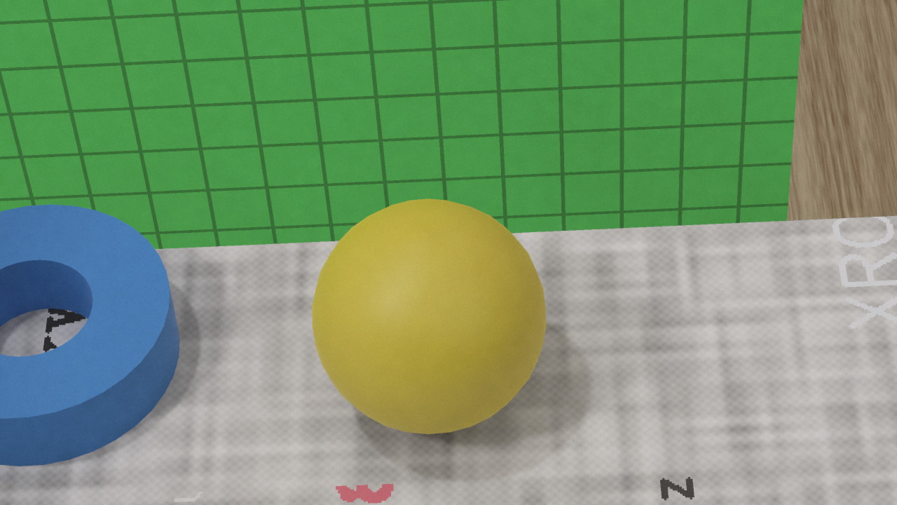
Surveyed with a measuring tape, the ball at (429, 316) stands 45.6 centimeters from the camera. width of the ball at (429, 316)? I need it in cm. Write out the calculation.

Depth = 45.6 cm (from the question)
Edges: (323, 367), (533, 266)
Span in the image = √((533 − 323)² + (367 − 266)²) = 233 px
Focal length ≈ 2430 px
Physical span = depth × span in the image / focal length = 45.6 × 233 / 2430 = 4.4 cm
